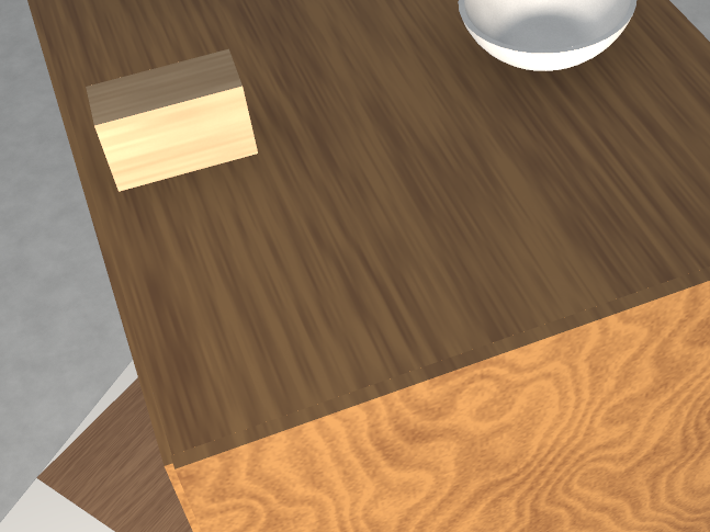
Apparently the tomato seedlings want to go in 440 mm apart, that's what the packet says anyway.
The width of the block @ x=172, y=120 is 68 mm.
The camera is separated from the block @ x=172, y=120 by 509 mm.
